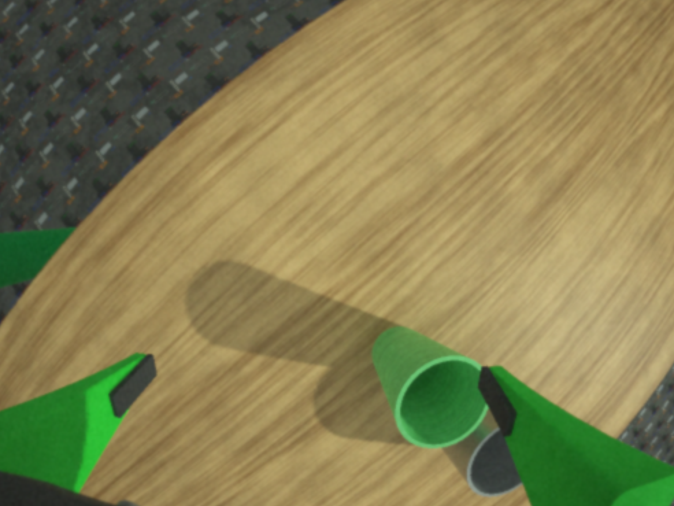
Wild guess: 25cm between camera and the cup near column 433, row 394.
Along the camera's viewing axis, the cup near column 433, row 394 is 30.2cm out.
